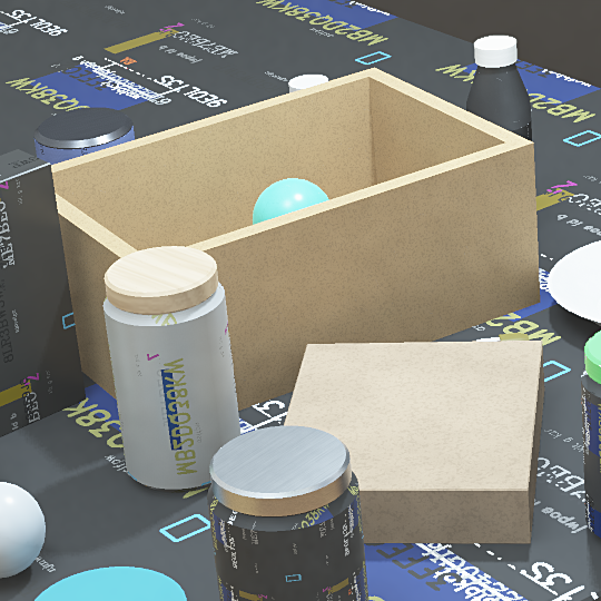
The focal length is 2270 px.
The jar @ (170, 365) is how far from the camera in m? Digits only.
1.36
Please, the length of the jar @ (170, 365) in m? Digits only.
0.15
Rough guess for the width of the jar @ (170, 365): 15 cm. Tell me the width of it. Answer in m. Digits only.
0.07
